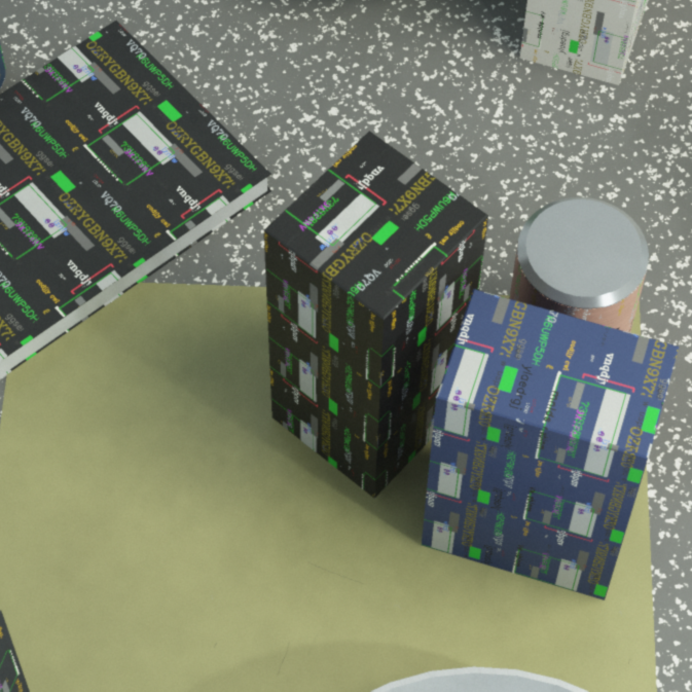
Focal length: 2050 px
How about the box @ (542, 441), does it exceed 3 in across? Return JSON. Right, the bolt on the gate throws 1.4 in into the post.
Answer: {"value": true}
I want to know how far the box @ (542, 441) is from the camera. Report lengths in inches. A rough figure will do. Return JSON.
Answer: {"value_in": 37}
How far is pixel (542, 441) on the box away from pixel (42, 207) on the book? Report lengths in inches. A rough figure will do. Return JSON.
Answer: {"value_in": 14}
